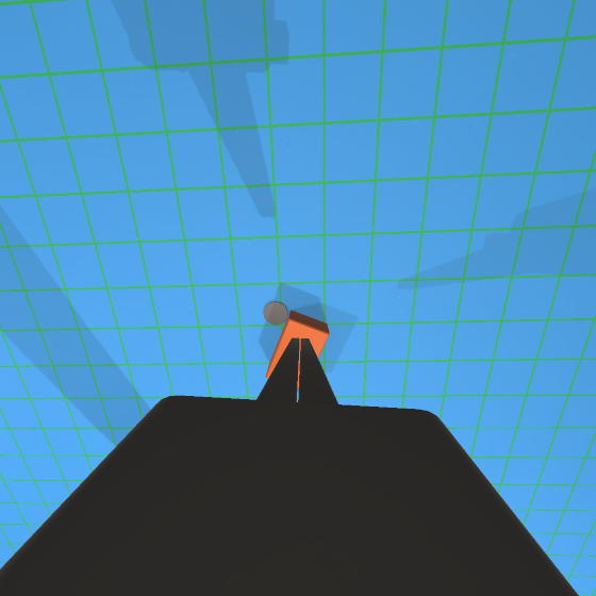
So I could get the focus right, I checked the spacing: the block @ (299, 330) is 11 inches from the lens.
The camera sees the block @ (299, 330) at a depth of 11 inches.
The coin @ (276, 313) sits 12.3 inches from the camera.
